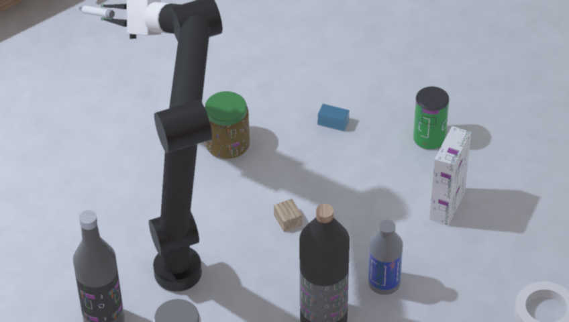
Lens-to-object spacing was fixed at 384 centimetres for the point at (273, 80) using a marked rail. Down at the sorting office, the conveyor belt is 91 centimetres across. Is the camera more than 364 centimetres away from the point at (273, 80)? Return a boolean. true
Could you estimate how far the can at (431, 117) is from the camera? 361 centimetres
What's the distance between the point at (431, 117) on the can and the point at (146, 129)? 64 centimetres
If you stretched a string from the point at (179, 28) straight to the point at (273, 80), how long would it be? 68 centimetres
